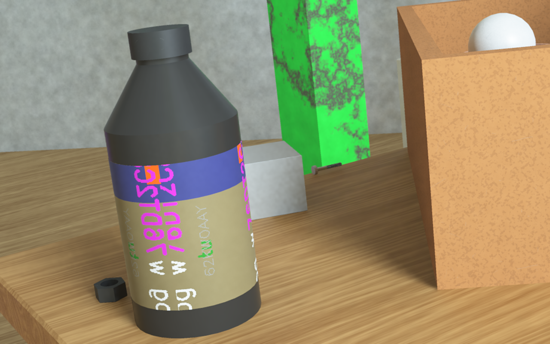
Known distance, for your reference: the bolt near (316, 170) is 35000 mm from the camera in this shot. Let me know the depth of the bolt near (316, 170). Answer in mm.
35000 mm can't be right. It looks like about 706 mm.

